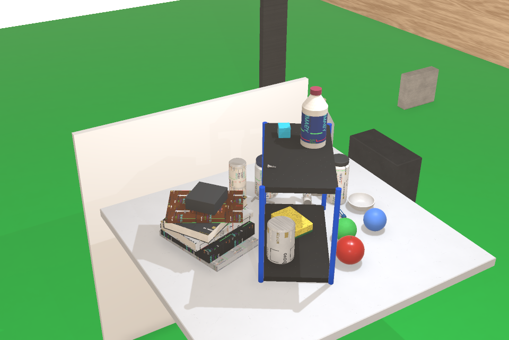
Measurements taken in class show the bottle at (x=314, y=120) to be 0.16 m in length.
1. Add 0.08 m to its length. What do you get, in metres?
That comes to 0.24 m.
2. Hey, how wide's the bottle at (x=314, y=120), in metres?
0.06 m wide.
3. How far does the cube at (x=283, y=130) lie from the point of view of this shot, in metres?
1.72 m from the camera.
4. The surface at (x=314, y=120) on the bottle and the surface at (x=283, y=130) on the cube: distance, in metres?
Straight line: 0.11 m.
